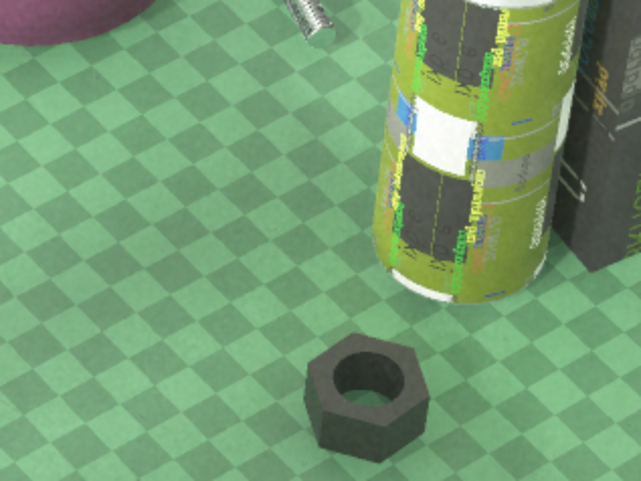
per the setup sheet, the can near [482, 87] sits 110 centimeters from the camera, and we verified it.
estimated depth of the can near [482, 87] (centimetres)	110
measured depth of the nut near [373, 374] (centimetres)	113
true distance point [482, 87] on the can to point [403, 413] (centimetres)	7
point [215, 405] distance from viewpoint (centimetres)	113
